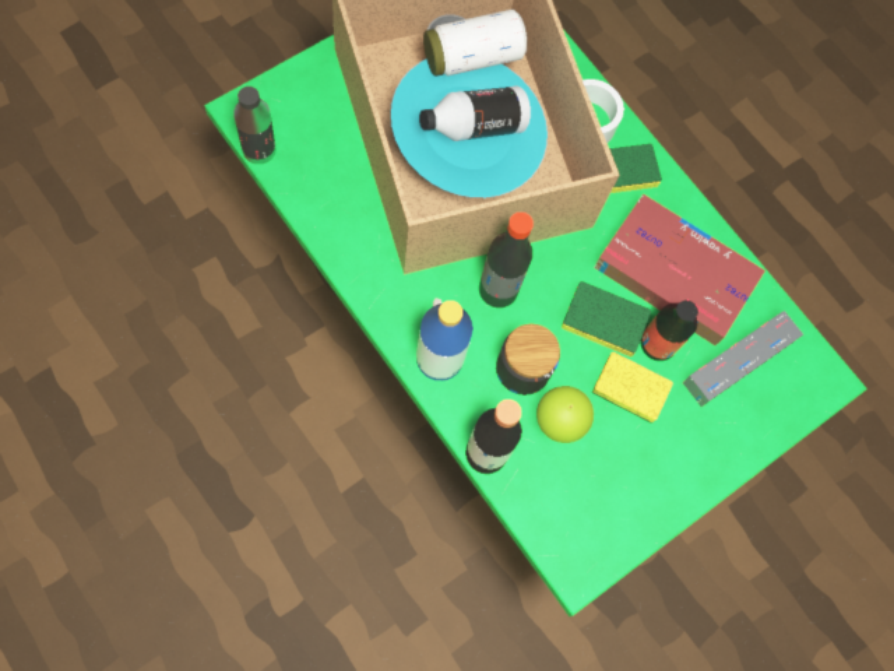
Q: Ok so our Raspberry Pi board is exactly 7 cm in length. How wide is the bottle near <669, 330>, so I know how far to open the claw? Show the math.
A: Distance from the camera ≈ 140.5 cm
Edges: (655, 316), (685, 341)
Size in the image = √((685 - 655)² + (341 - 316)²) = 39 px
Focal length ≈ 1020 px
Actual size = distance from the camera · size in the image / focal length = 140.5 · 39 / 1020 = 5.4 cm
